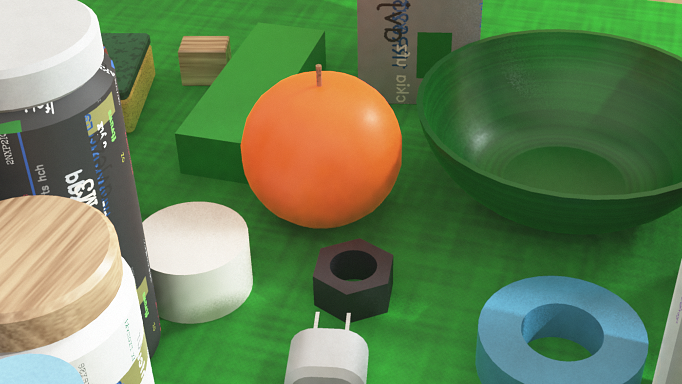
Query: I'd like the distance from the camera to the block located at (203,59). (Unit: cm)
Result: 57.7 centimetres.
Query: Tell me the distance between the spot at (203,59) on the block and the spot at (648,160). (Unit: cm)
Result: 24.9 centimetres.
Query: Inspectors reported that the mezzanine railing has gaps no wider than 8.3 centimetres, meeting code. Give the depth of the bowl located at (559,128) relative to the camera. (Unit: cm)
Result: 53.3 centimetres.
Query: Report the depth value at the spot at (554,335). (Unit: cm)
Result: 42.1 centimetres.
